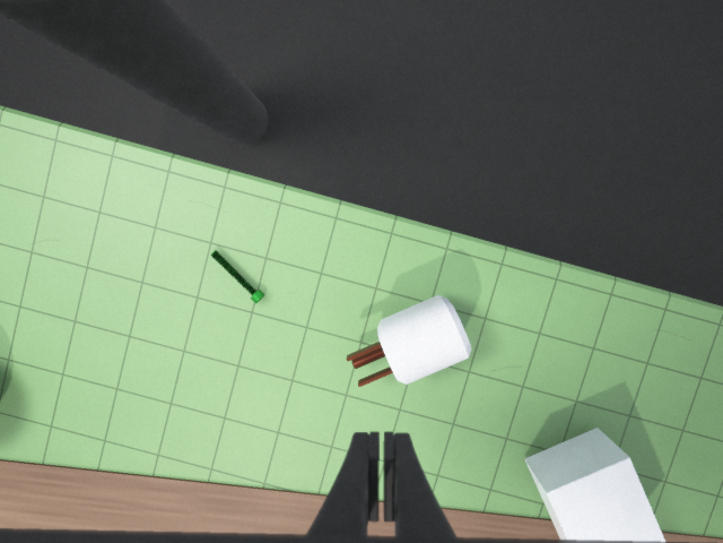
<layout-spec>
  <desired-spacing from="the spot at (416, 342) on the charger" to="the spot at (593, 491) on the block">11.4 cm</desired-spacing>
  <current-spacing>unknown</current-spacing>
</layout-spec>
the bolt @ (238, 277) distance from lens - 26.9 cm.
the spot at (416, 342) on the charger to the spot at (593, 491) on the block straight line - 10.2 cm.
